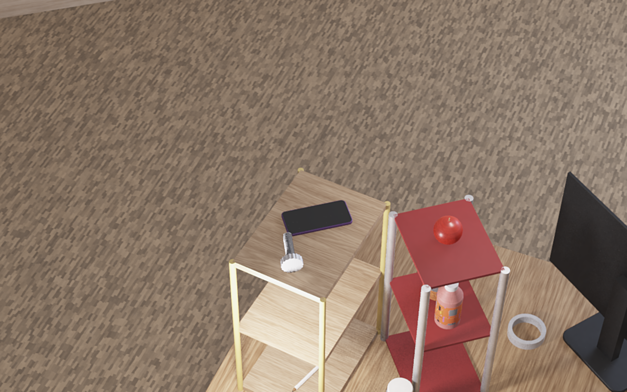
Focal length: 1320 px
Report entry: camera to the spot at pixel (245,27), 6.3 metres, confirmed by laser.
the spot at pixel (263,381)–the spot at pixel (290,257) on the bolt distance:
0.61 metres.
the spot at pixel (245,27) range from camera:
6.3 metres.
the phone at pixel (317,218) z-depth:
3.43 metres.
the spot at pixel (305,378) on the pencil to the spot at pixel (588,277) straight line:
0.86 metres.
